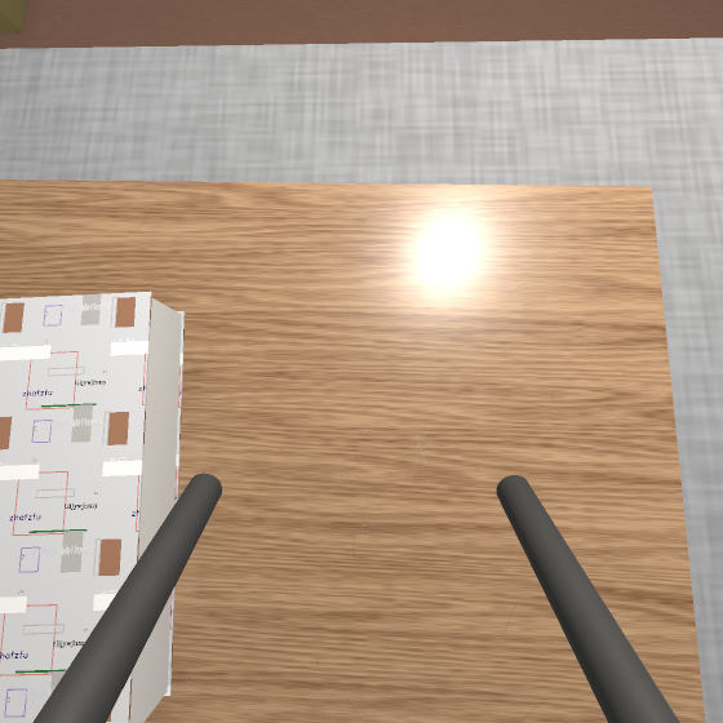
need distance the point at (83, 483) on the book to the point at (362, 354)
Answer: 14.9cm
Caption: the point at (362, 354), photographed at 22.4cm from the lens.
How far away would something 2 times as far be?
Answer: 44.8cm
